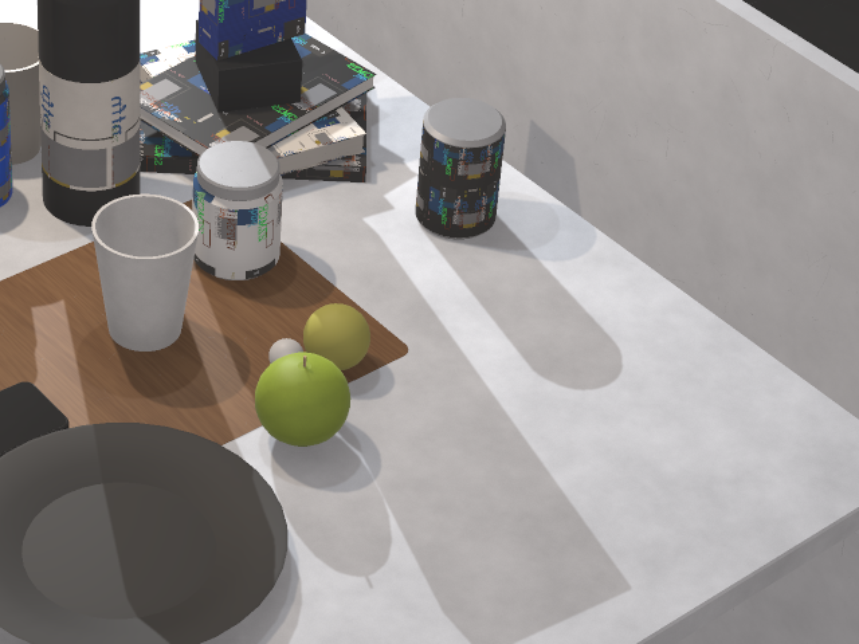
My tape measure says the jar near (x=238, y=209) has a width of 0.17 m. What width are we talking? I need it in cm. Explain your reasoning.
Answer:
Physical span ≈ 17.0 cm (given)
There's nothing to calculate: the width is 17.0 cm.
